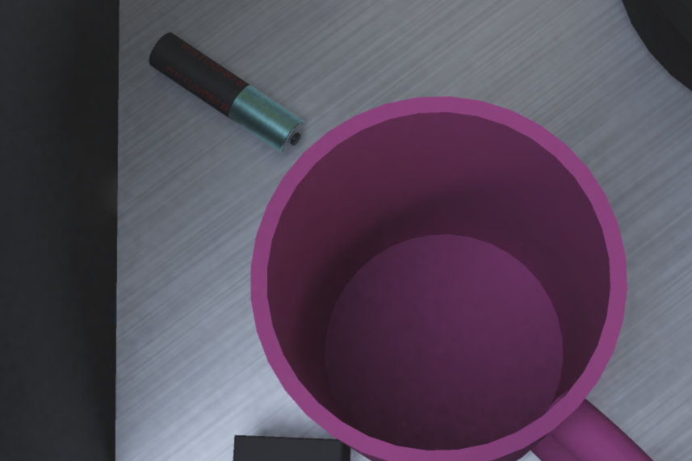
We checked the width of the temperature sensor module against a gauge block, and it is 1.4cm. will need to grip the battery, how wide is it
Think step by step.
Depth ≈ 36.0 cm
Edges: (215, 109), (237, 77)
Apparent size = √((237 - 215)² + (109 - 77)²) = 39 px
Focal length ≈ 1370 px
Real size = depth × apparent size / focal length = 36.0 × 39 / 1370 = 1.0 cm
